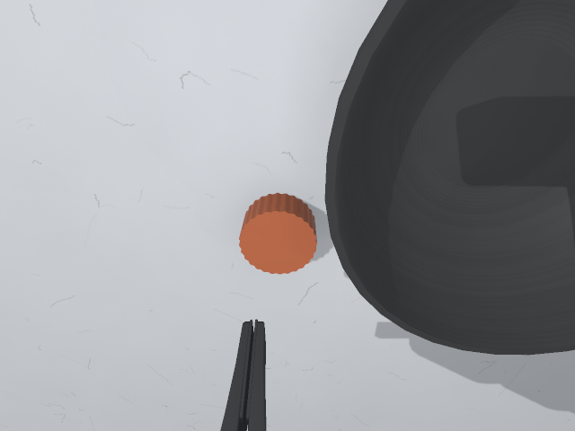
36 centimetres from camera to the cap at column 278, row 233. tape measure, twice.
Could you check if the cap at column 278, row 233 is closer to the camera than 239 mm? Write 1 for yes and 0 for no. 0
